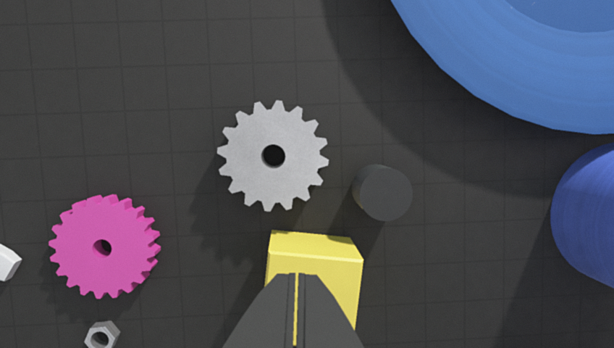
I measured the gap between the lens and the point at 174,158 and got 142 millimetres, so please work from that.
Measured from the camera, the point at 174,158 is 142 millimetres away.
